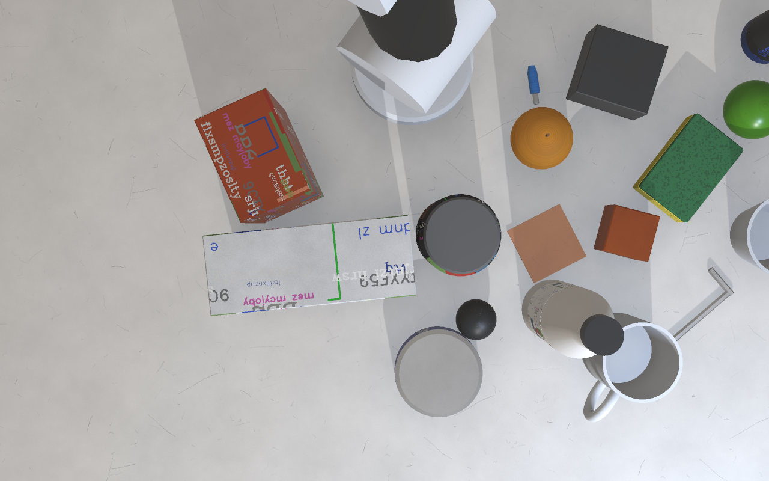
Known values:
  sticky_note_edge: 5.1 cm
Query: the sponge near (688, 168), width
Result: 6.3 cm
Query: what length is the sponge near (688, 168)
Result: 9.4 cm
